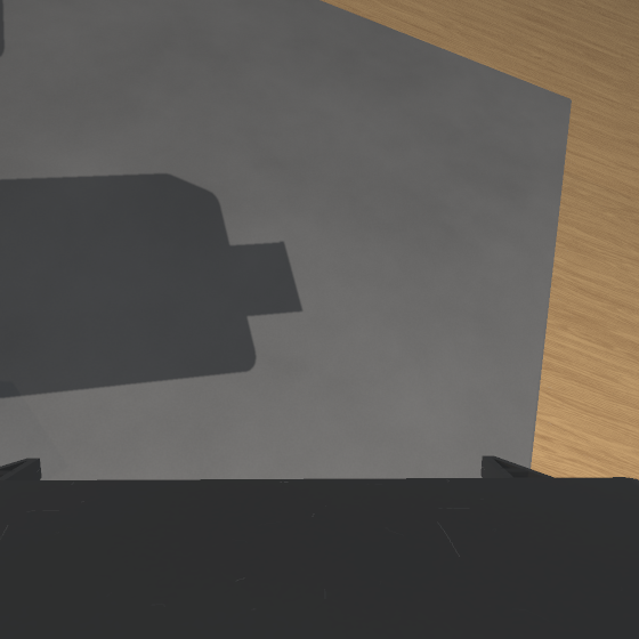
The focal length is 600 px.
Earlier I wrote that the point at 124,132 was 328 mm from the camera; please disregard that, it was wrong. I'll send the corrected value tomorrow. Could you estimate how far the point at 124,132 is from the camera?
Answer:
305 mm
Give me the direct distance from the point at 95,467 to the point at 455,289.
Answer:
183 mm
